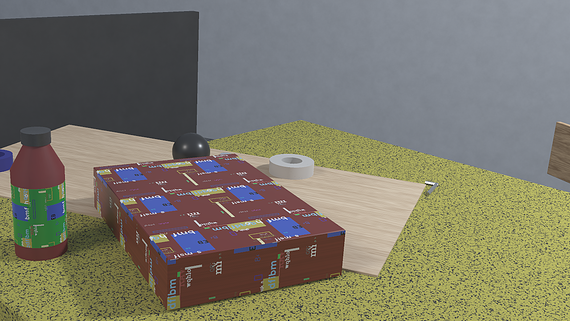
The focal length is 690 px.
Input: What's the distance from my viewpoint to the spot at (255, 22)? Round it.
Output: roughly 338 centimetres
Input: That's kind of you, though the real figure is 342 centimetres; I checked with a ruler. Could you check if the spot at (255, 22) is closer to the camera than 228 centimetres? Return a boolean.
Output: false
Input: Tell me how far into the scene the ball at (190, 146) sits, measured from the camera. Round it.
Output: roughly 102 centimetres
